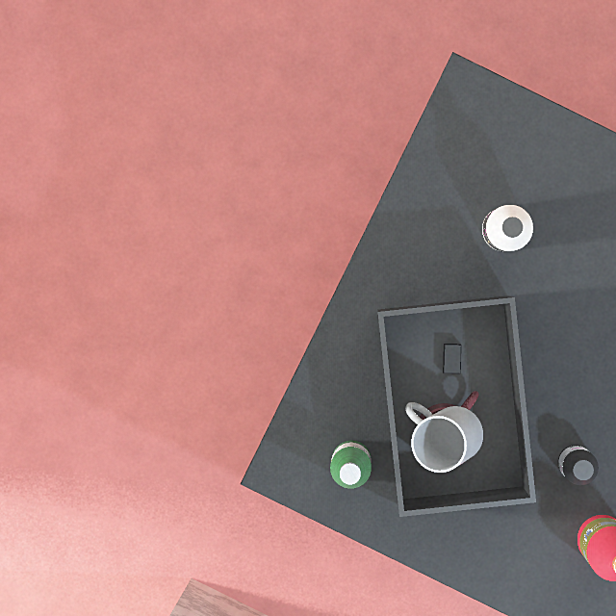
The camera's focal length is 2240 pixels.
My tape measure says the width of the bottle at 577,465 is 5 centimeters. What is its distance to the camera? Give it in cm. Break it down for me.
True size ≈ 5.0 cm, as given
Endpoints: (565, 477), (590, 452)
Apparent size = √((590 − 565)² + (477 − 452)²) = 35 px
Distance from the camera = focal length × true size / apparent size = 2240 × 5.0 / 35 = 320.0 cm
